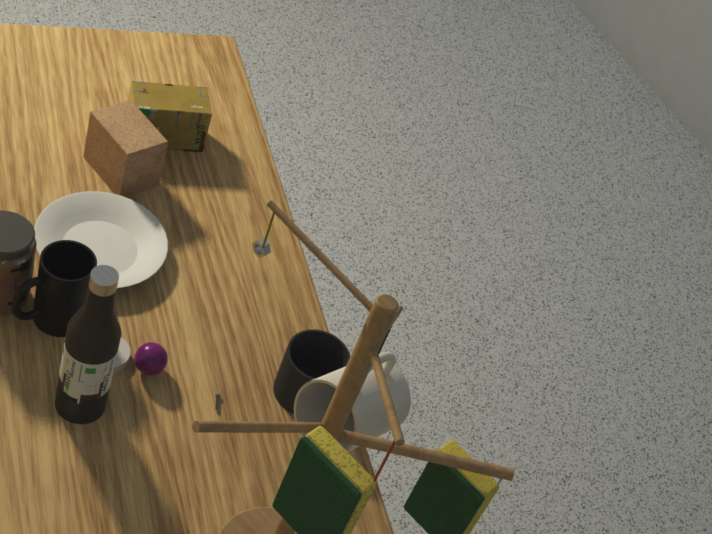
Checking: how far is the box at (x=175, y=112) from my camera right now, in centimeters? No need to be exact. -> Estimated at 172cm.
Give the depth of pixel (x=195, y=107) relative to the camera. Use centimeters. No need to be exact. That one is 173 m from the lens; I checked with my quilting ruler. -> 173 m can't be right. It looks like about 173cm.
